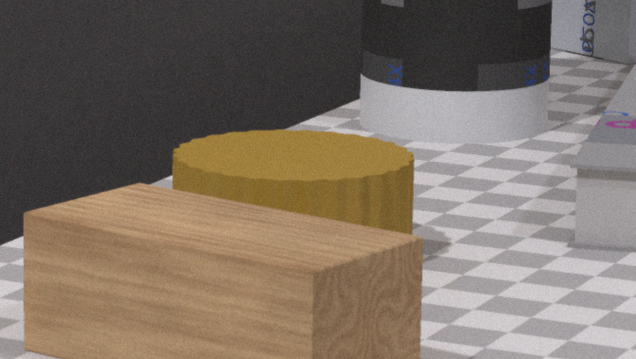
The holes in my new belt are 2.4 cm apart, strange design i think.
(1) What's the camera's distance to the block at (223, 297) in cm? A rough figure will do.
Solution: 60 cm
